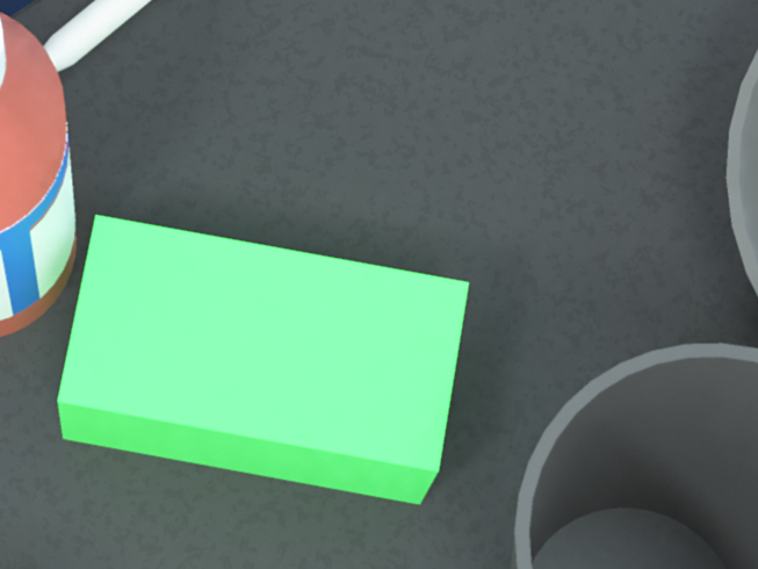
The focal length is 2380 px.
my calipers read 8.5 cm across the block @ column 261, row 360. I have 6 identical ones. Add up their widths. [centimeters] 51
